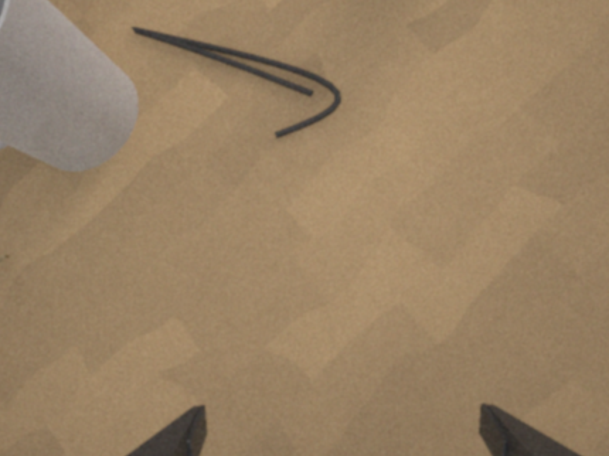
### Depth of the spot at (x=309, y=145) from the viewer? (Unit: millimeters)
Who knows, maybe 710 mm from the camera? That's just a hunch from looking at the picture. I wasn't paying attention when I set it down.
283 mm.

